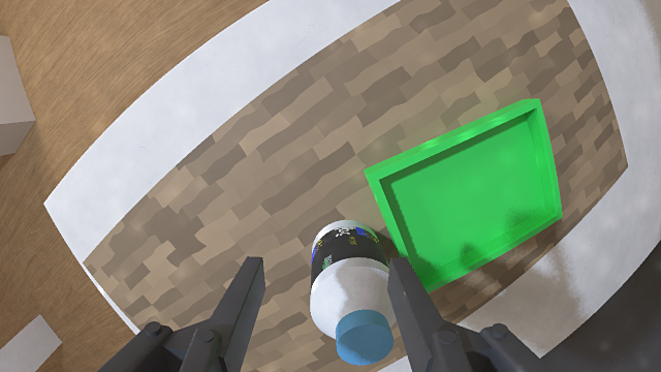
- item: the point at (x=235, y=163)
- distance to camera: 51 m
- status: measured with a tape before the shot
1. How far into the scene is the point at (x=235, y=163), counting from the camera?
About 0.24 m, going by the photo. Is 51 m a typo?
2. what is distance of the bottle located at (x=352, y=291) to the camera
about 0.16 m
